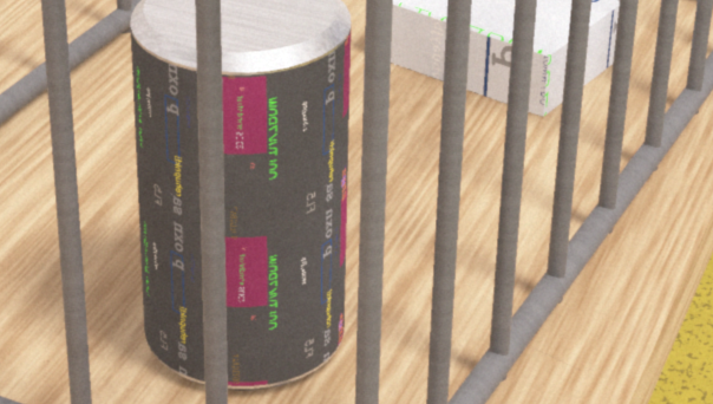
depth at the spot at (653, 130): 0.725m.
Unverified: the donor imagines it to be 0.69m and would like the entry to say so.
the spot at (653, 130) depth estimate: 0.725m.
